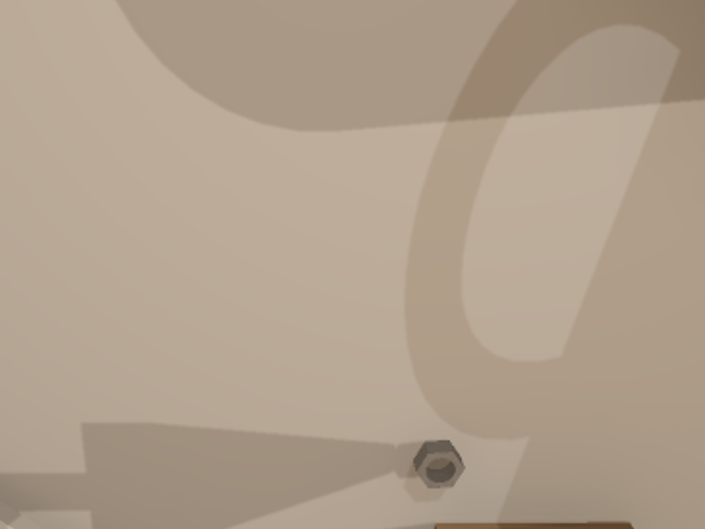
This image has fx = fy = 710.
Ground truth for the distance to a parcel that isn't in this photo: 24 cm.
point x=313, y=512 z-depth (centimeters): 16.5
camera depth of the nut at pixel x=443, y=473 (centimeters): 16.1
